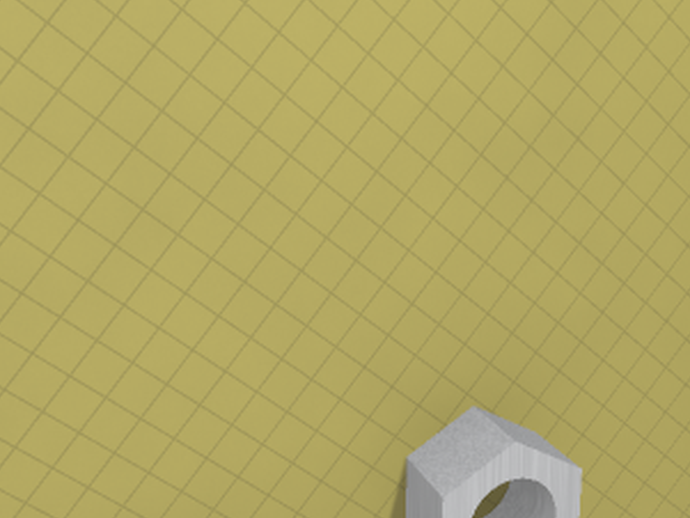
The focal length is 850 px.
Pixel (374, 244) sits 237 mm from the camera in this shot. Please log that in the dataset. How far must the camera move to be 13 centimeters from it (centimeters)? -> 10.7 centimeters.
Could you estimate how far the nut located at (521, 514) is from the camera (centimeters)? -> 26.8 centimeters.
